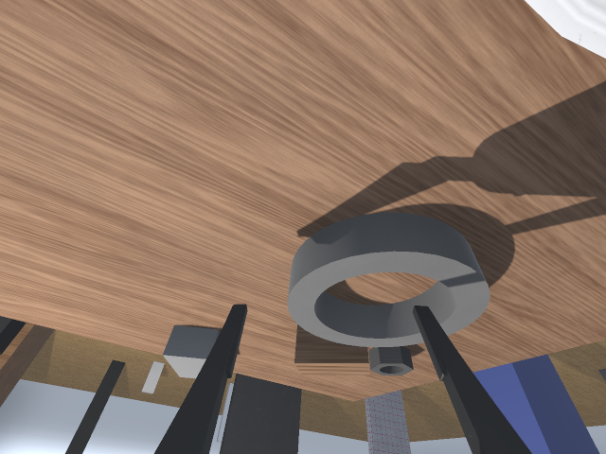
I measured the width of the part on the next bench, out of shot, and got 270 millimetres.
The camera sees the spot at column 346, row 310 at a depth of 193 millimetres.
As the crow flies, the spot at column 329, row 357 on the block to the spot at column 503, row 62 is 195 millimetres.
